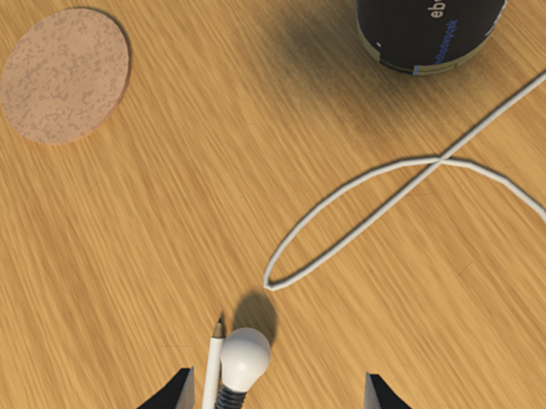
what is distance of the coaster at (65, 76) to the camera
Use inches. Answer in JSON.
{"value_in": 10.8}
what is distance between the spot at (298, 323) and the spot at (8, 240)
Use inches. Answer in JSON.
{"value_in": 7.7}
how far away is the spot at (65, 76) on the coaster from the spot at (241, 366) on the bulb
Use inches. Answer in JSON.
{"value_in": 8.7}
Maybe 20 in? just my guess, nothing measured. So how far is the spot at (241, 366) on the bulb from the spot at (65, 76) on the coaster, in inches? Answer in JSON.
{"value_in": 8.7}
